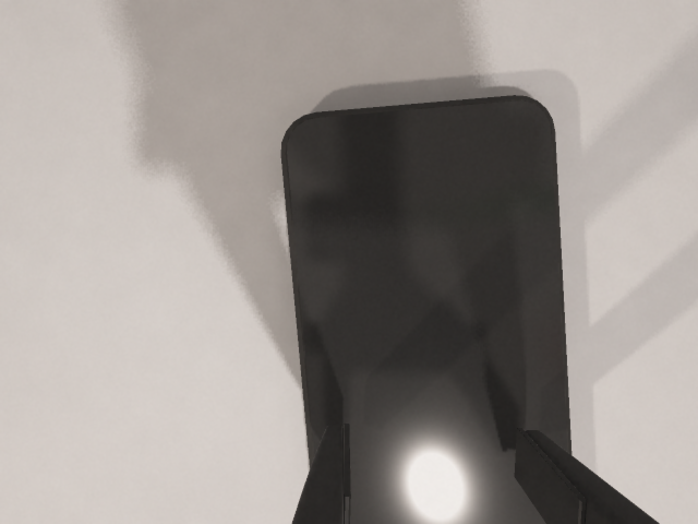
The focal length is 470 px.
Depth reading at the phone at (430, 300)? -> Around 5.3in.
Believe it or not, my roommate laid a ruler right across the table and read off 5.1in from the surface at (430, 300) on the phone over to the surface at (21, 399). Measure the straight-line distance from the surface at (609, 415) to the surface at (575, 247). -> Around 2.1in.
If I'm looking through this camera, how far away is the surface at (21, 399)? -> Around 5.7in.
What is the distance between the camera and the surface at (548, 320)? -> Around 5.3in.
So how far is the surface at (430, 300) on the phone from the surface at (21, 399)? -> 5.1in.
